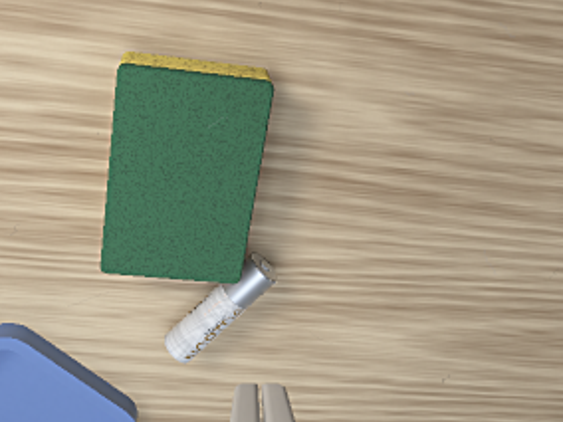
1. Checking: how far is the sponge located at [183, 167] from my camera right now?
278 millimetres
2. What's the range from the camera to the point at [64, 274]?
325 millimetres
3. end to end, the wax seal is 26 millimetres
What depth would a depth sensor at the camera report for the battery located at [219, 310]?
326 millimetres
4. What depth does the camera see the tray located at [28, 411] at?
360 millimetres
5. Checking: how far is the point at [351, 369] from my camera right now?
379 millimetres
